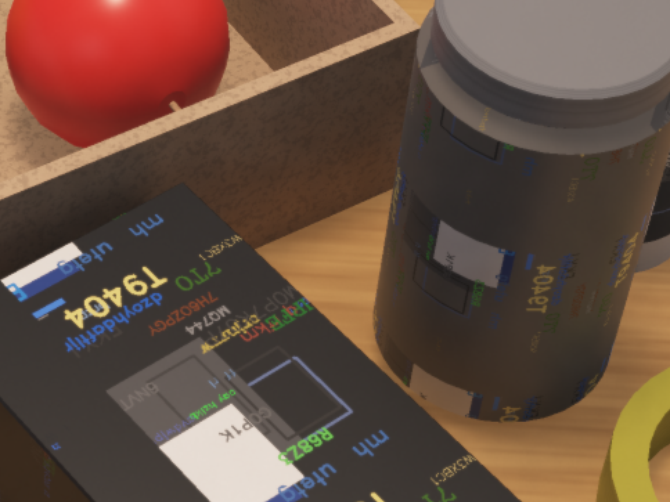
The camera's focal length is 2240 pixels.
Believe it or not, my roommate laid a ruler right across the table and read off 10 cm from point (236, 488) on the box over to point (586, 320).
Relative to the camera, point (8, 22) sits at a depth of 57 cm.
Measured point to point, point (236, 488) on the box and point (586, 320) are 10 cm apart.
